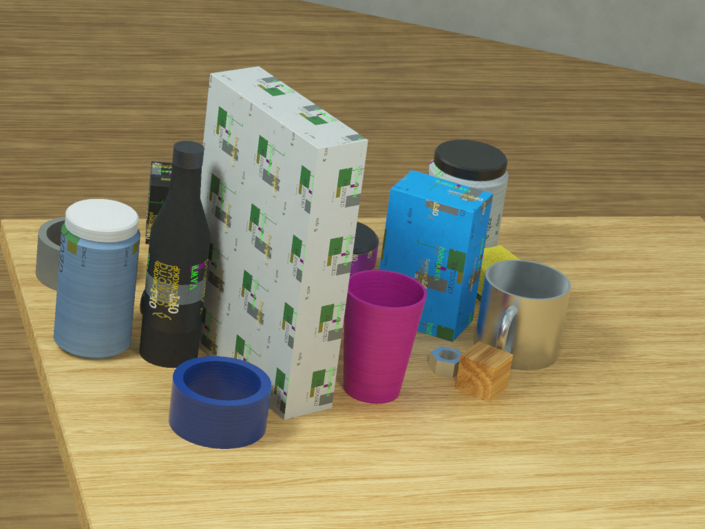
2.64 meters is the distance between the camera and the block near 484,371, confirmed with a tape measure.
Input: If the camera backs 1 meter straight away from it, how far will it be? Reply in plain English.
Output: That comes to 3.64 meters.
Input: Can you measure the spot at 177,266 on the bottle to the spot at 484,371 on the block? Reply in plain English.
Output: I get 0.36 meters.
